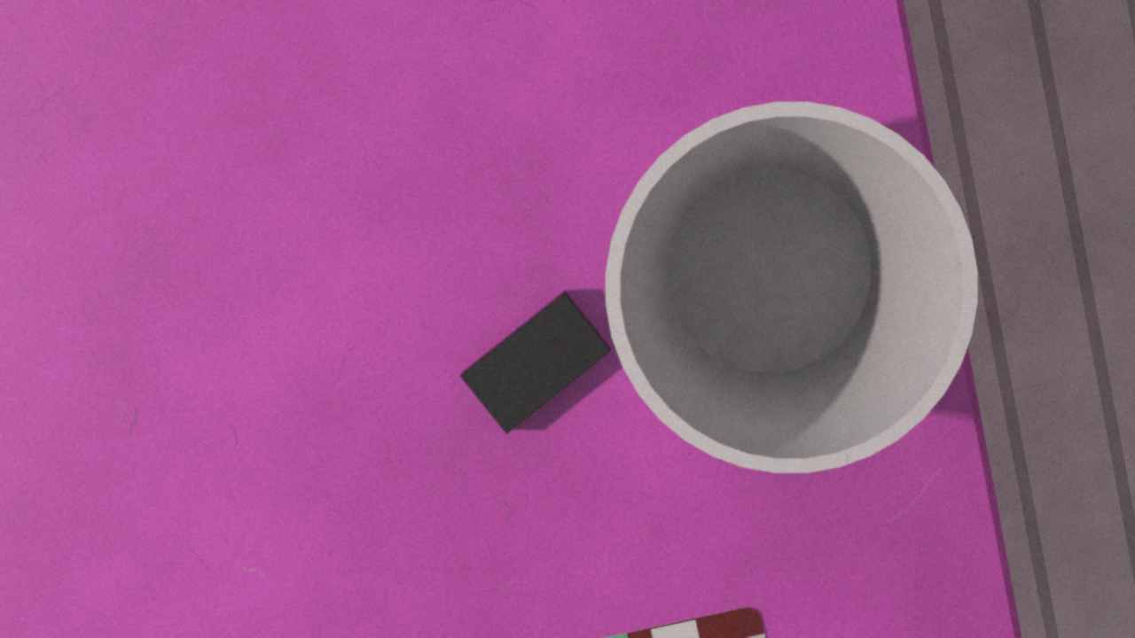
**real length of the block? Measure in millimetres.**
31 mm

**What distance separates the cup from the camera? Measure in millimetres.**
736 mm

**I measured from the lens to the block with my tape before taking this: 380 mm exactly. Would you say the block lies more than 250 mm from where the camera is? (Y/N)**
Y

